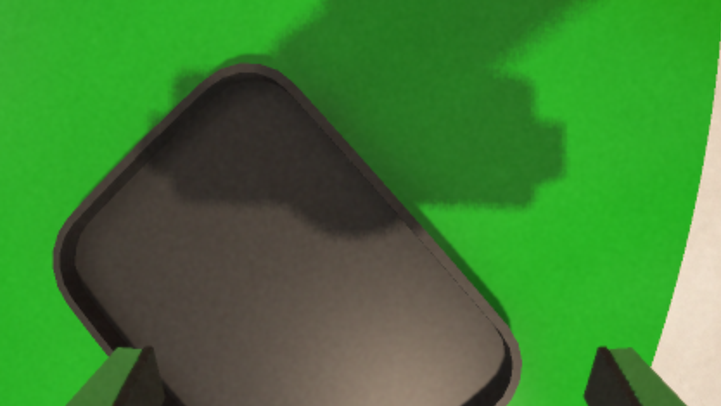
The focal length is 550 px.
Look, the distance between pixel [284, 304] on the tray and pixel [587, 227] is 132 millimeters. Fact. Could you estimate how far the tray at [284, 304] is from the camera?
About 222 millimeters.
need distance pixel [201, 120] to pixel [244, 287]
About 73 millimeters.
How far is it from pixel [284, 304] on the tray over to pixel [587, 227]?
132 millimeters.
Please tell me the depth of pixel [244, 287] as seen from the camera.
About 222 millimeters.
